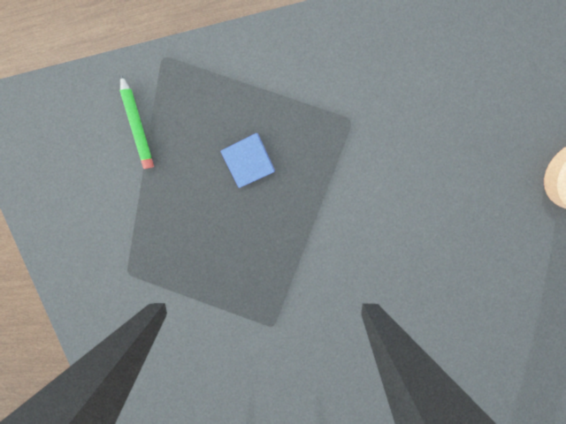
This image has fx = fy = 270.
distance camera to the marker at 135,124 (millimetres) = 379
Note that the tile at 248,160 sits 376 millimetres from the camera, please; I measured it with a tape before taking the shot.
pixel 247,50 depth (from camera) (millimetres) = 350
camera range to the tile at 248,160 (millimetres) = 376
